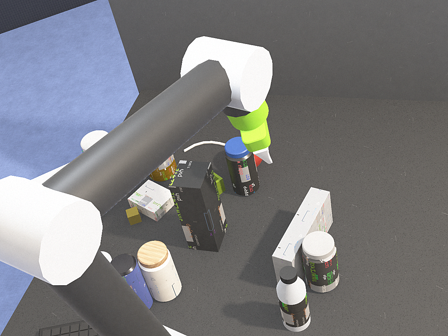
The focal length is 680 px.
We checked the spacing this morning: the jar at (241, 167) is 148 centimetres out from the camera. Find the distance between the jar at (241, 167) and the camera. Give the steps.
Distance from the camera ≈ 148.0 cm (as stated)
There's nothing to calculate: the depth is 148.0 cm.
